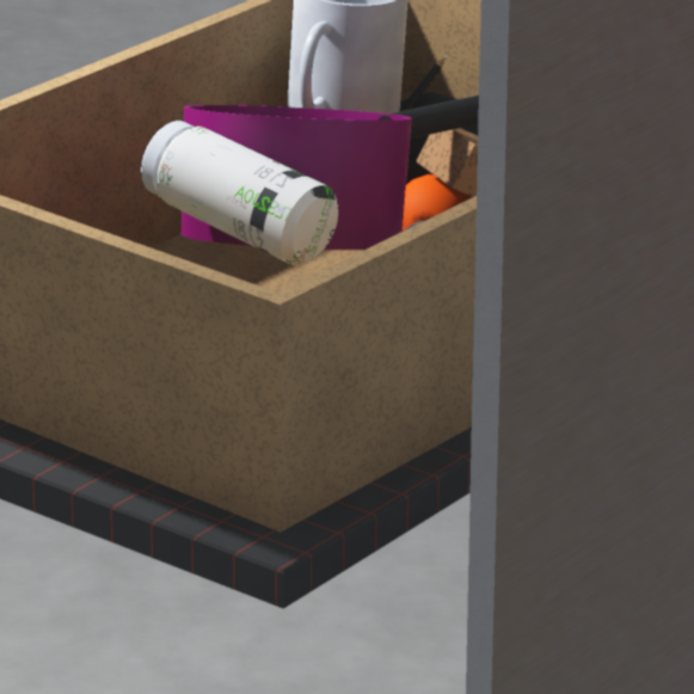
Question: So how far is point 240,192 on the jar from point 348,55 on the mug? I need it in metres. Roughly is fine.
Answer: 0.3

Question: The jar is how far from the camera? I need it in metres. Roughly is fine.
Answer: 2.6

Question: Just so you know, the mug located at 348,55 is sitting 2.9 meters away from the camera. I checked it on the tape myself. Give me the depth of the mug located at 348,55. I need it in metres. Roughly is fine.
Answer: 2.9

